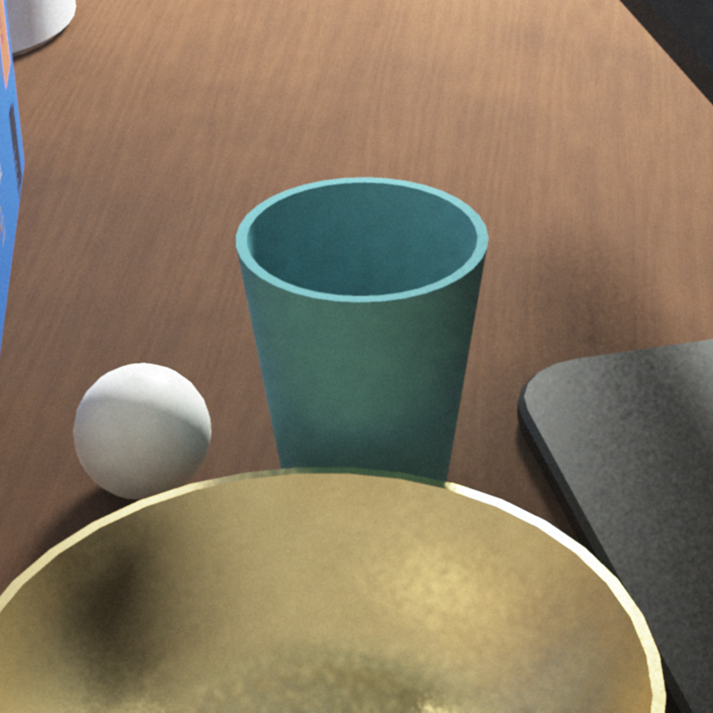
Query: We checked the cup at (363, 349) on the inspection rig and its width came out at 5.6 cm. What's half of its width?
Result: 2.8 cm
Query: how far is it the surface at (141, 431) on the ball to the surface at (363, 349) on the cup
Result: Approx. 6.7 cm
